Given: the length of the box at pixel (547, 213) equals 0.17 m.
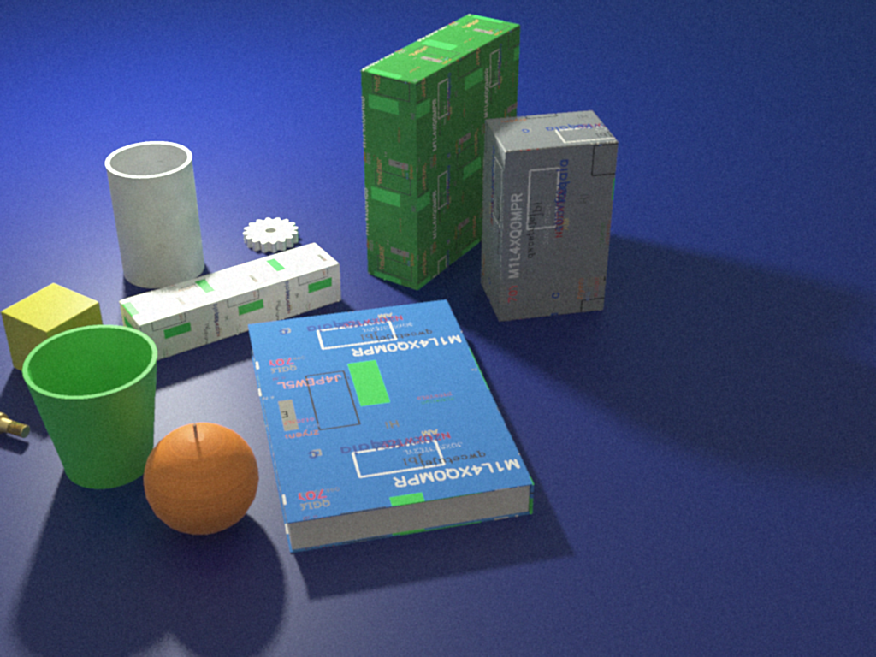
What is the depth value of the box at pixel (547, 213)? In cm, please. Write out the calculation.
Actual size = 17.0 cm, as given
Edges: (546, 315), (552, 114)
Apparent size = sqrt((552 - 546)^2 + (315 - 114)^2) = 201 px
Focal length ≈ 1190 px
Depth = focal length * actual size / apparent size = 1190 * 17.0 / 201 = 100.6 cm
